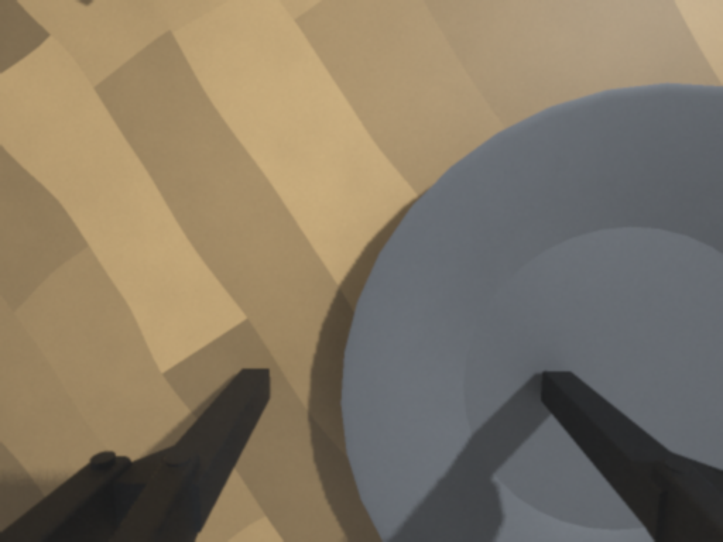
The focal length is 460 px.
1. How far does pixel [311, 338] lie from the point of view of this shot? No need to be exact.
The camera is separated from pixel [311, 338] by 15 cm.
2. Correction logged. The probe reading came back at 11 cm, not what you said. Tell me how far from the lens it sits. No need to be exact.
Along the camera's viewing axis, pixel [311, 338] is 11 cm out.
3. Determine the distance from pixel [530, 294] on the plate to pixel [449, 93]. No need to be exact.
A straight line from pixel [530, 294] on the plate to pixel [449, 93] would be 5 cm long.
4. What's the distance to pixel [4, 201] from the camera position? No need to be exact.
In camera coordinates, pixel [4, 201] has a depth of 11 cm.
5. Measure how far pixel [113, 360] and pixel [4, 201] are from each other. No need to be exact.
The vector from pixel [113, 360] to pixel [4, 201] has a length of 5 cm.
